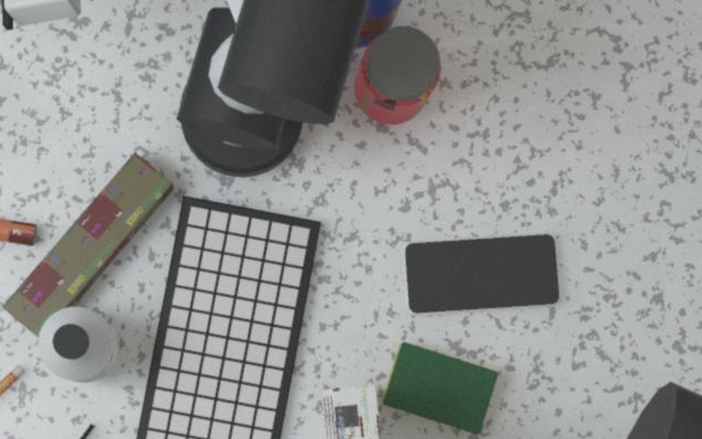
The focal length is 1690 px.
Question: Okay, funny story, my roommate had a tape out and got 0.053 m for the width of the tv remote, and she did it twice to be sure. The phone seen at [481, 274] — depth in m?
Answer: 1.6 m.

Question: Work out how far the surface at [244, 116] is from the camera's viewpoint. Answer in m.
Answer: 1.4 m.

